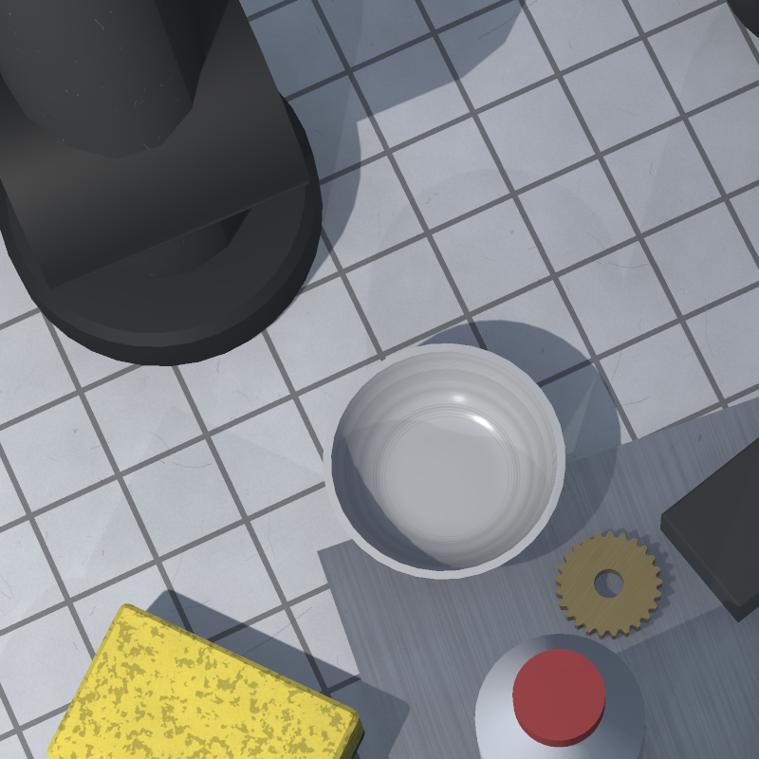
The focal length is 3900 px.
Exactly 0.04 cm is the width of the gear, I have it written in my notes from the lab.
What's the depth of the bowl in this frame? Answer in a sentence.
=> It's about 1.42m away.
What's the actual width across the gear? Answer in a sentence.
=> That 0.04 cm doesn't fit this picture. I'd estimate 0.04m.
